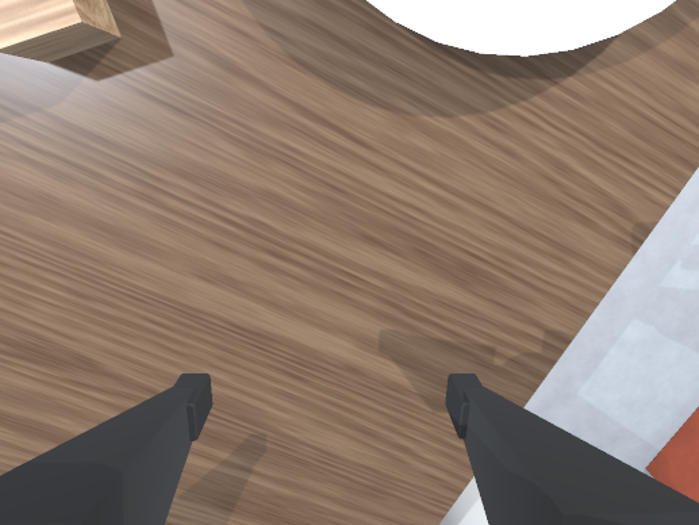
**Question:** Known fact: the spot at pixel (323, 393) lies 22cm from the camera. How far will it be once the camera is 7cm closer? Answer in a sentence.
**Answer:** It works out to 15cm.

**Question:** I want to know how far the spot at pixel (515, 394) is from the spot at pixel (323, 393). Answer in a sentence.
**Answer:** It comes to 10.2cm.

